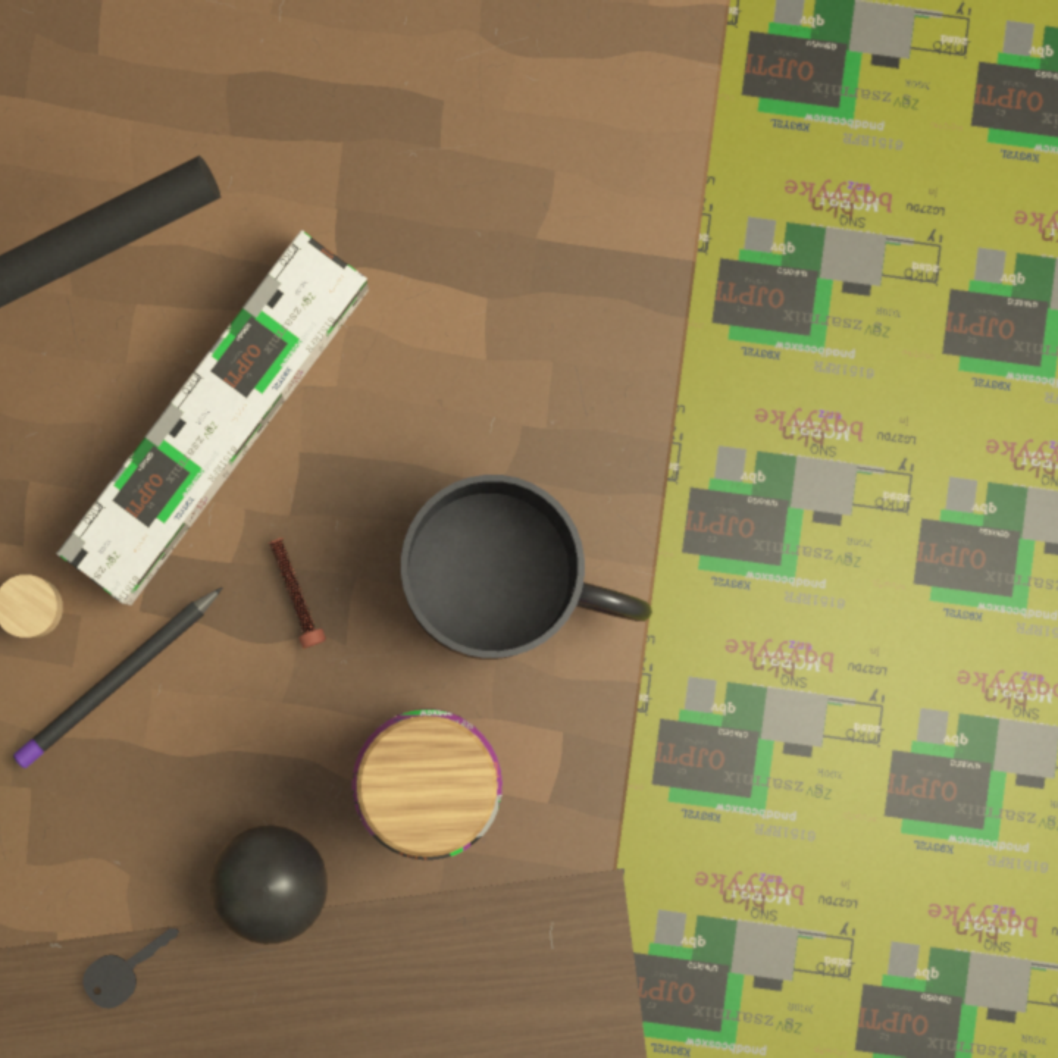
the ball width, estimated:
0.2 ft
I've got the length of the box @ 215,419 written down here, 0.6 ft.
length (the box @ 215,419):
0.6 ft
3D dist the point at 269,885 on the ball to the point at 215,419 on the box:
0.7 ft
